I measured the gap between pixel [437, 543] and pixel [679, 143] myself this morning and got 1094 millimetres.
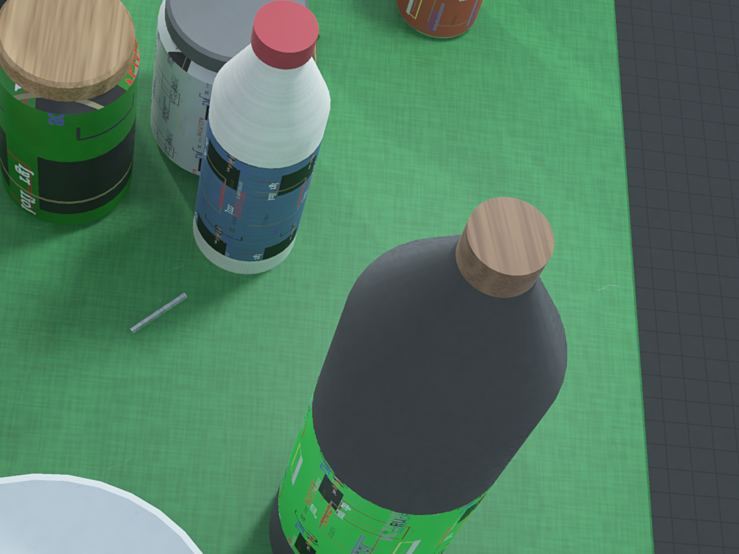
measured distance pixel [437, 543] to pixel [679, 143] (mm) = 1094
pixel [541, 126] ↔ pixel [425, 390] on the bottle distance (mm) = 296
